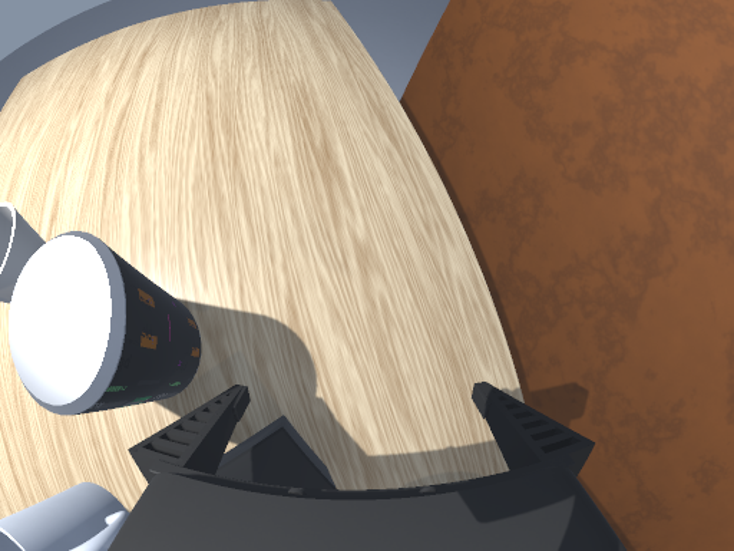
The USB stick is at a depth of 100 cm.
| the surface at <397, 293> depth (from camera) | 22.2 cm. |
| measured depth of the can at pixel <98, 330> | 6.7 cm. |
